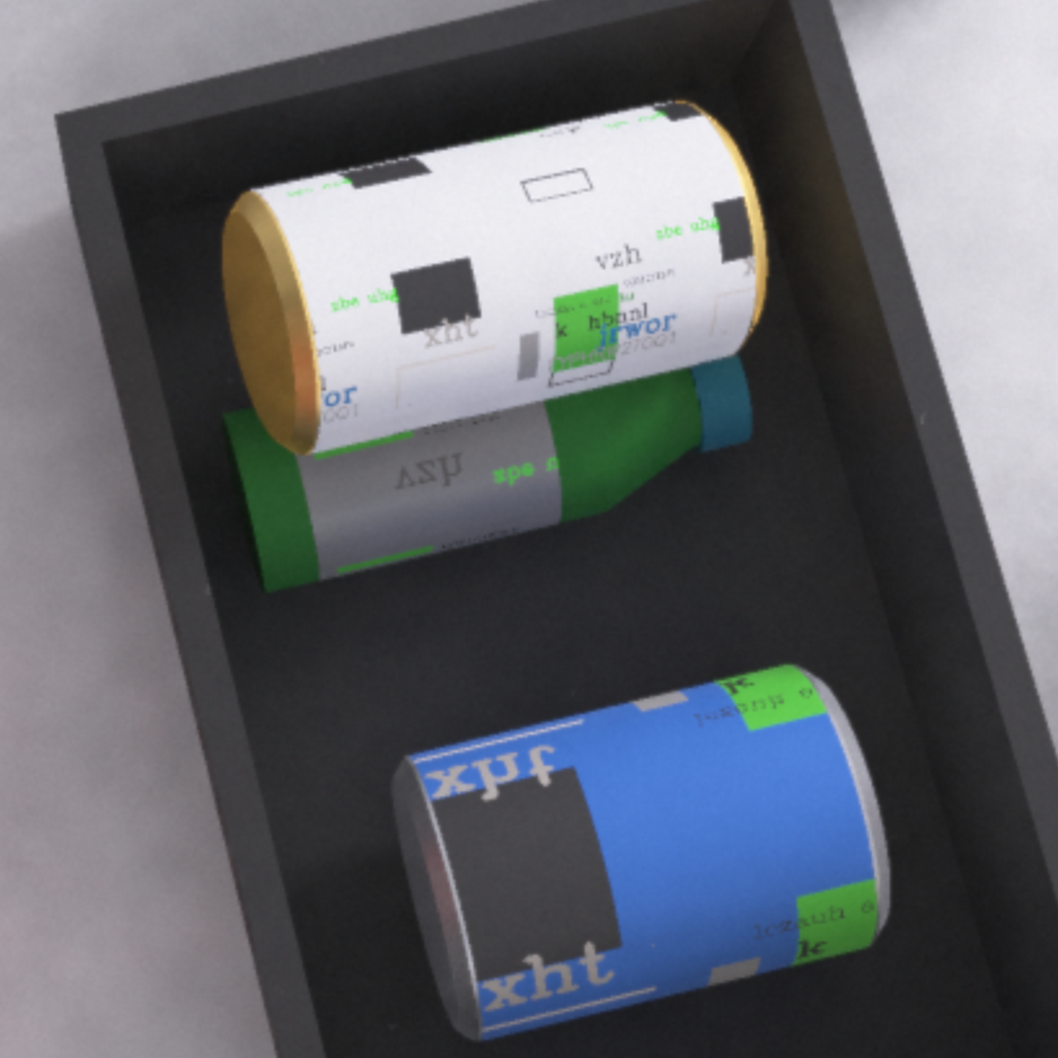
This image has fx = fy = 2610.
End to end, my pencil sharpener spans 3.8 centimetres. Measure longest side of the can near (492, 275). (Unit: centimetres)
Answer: approx. 13.3 centimetres
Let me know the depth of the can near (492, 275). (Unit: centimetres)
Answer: approx. 61.9 centimetres
